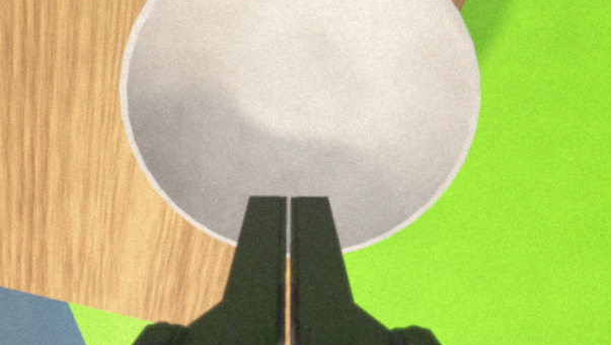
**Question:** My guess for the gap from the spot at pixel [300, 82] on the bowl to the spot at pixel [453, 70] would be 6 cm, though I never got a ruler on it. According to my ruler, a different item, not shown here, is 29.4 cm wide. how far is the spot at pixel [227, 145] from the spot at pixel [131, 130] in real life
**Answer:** About 5.6 cm.

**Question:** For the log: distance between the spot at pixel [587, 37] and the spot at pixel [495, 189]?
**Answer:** About 9.2 cm.

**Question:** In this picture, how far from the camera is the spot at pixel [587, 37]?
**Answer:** About 20.2 cm.

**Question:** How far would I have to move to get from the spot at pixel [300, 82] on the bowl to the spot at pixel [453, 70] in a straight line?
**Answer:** About 7.4 cm.

